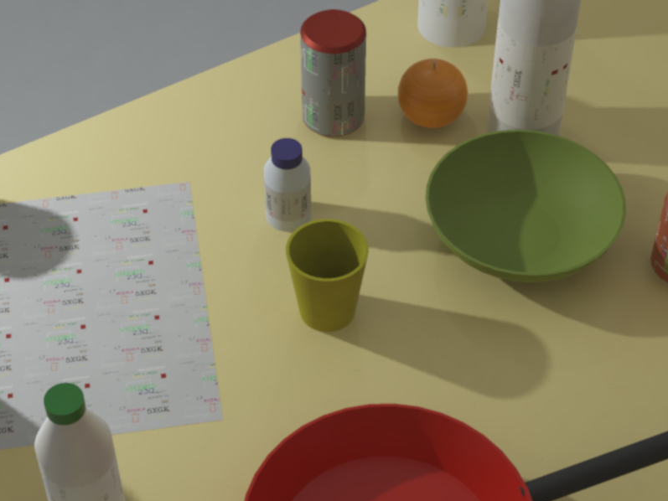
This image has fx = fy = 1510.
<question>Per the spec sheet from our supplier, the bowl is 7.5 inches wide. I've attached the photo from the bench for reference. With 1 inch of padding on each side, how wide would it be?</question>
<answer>9.5 inches</answer>
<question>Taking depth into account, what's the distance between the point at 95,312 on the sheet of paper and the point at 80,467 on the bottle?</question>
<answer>11.6 inches</answer>
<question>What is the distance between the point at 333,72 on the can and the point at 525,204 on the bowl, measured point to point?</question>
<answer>9.2 inches</answer>
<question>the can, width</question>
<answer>2.5 inches</answer>
